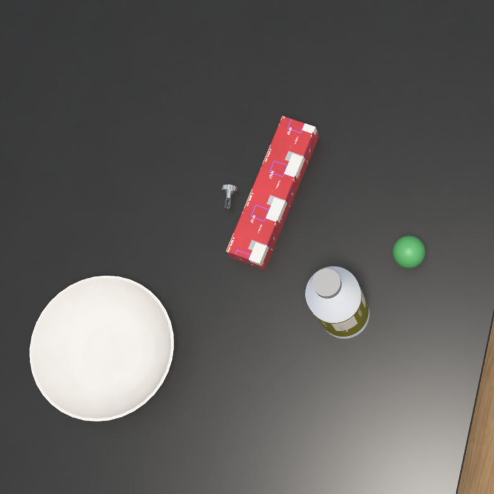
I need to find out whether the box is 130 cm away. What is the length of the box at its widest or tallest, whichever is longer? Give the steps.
Depth ≈ 133.7 cm
Endpoints: (244, 262), (301, 122)
Size in pixels = sqrt((301 - 244)^2 + (262 - 122)^2) = 151 px
Focal length ≈ 1090 px
True size = depth * size in pixels / focal length = 133.7 * 151 / 1090 = 18.5 cm
